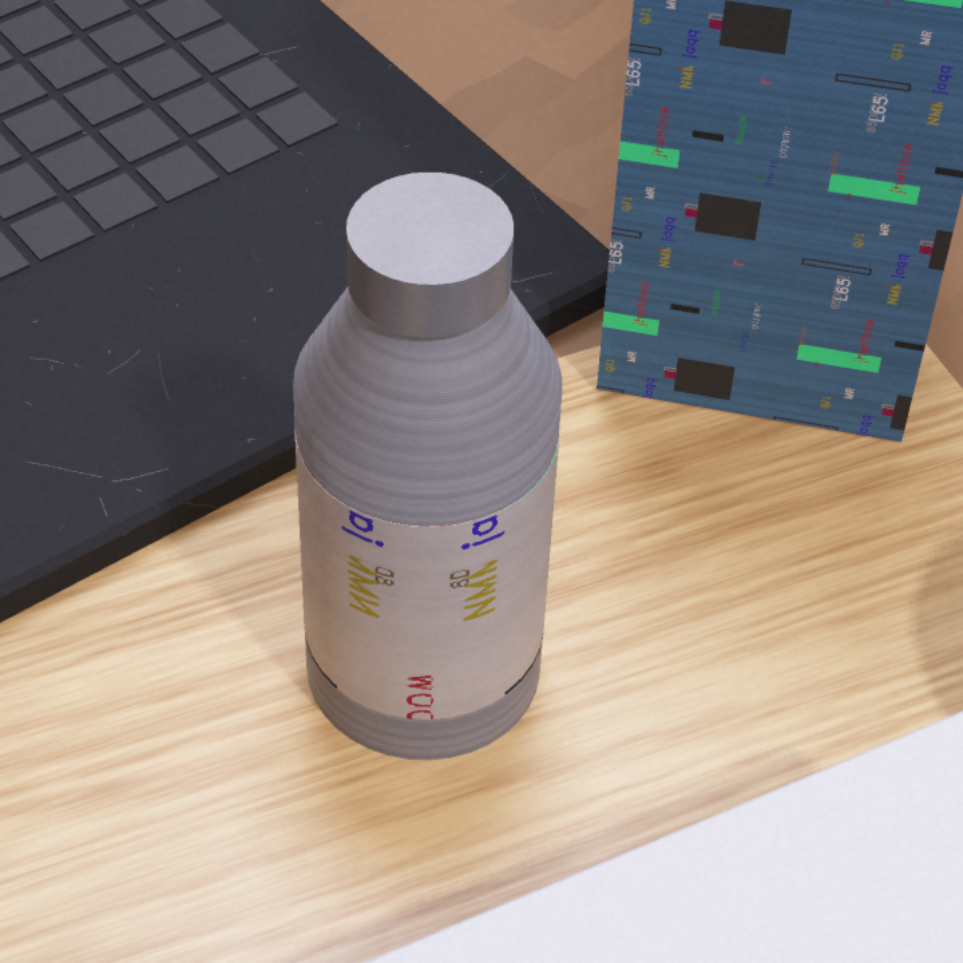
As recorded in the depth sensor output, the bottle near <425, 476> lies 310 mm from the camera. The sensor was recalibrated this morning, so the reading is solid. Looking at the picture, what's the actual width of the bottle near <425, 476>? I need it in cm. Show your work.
Depth = 31.0 cm (your figure)
Endpoints: (297, 466), (555, 466)
Size in the image = 555 − 297 = 258 px
Focal length ≈ 2270 px
Physical size = depth × size in the image / focal length = 31.0 × 258 / 2270 = 3.5 cm
